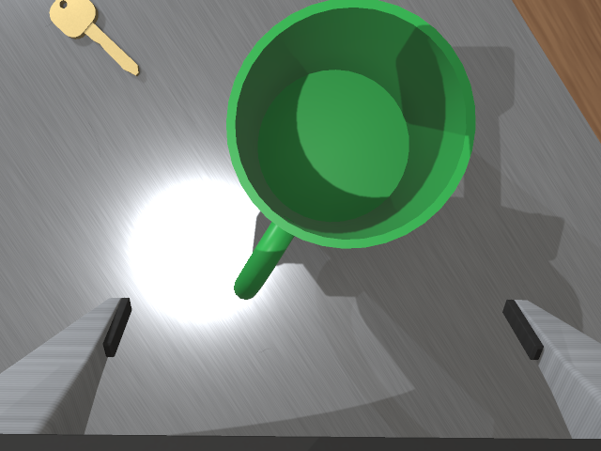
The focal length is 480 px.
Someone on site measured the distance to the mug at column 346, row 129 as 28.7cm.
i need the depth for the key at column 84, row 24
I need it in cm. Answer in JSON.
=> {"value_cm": 28.3}
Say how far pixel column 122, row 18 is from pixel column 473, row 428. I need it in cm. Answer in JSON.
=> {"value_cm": 33}
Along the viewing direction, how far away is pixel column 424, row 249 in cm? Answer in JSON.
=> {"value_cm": 29.7}
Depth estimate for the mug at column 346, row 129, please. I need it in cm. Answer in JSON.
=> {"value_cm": 28.7}
